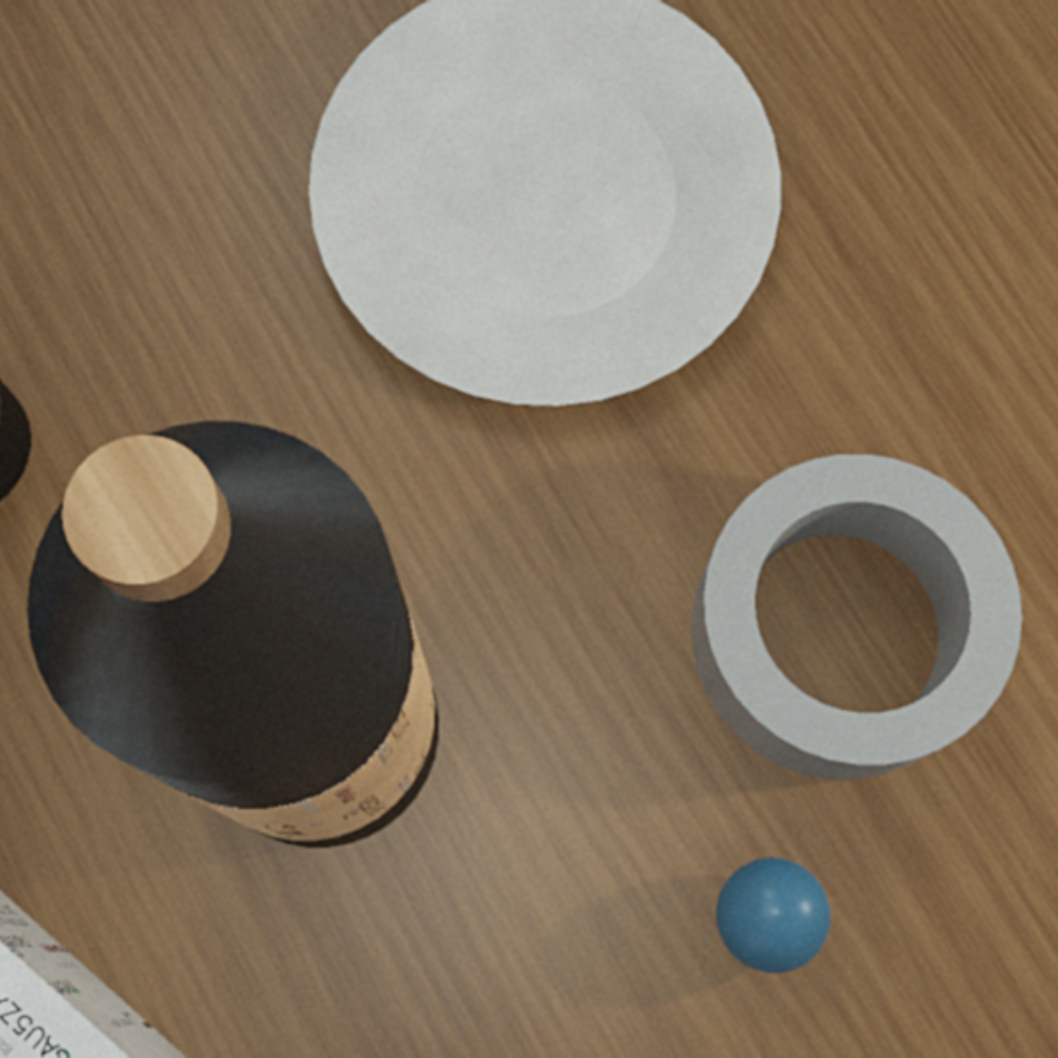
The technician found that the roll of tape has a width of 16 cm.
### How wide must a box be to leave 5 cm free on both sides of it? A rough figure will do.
26 cm

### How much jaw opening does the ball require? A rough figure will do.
5 cm

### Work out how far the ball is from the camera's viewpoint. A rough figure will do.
79 cm

